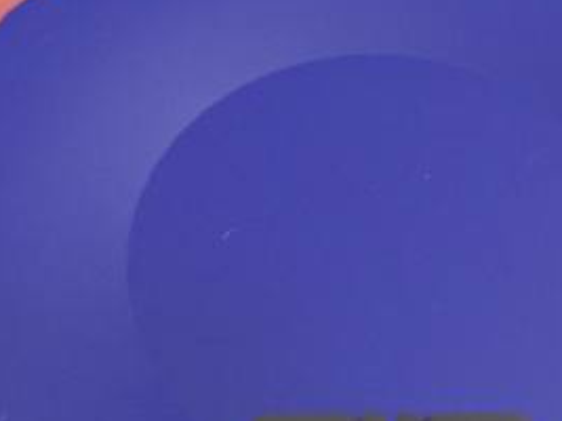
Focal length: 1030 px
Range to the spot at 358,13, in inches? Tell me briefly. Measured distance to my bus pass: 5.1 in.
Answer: Around 8.8 in.
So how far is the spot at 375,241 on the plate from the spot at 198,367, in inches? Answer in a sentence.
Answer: The distance is about 1.6 in.
